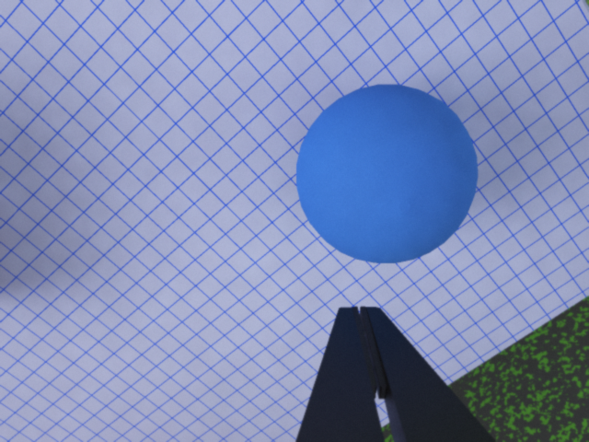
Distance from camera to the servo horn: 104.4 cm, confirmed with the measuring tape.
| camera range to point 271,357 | 25.7 cm |
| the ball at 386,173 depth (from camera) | 14.7 cm |
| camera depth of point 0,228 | 22.4 cm |
